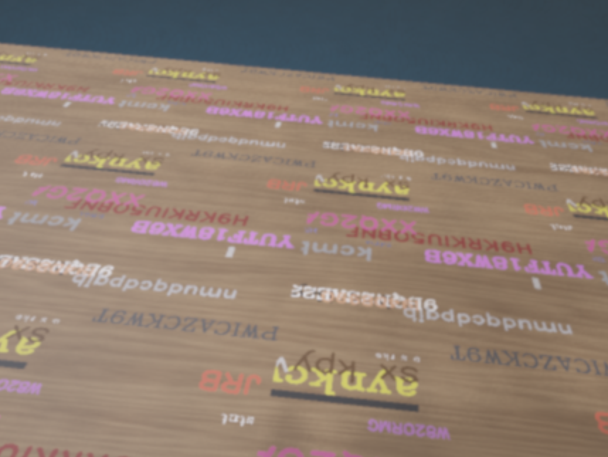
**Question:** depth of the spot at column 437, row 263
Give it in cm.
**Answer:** 31.6 cm.

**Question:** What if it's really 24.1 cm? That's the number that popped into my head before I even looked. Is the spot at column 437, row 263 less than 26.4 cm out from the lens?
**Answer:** Nope.

